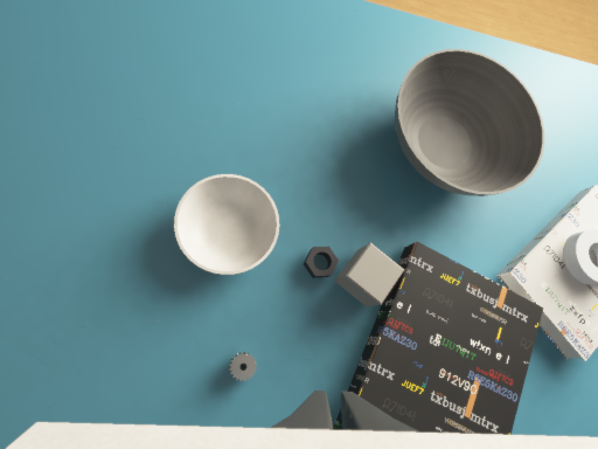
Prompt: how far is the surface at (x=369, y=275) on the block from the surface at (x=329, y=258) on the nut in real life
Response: 5.2 centimetres.

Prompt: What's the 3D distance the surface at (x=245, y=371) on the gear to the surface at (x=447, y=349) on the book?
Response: 21.1 centimetres.

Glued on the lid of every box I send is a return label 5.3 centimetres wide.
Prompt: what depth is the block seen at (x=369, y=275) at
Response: 40.4 centimetres.

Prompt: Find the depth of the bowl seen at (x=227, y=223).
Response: 43.3 centimetres.

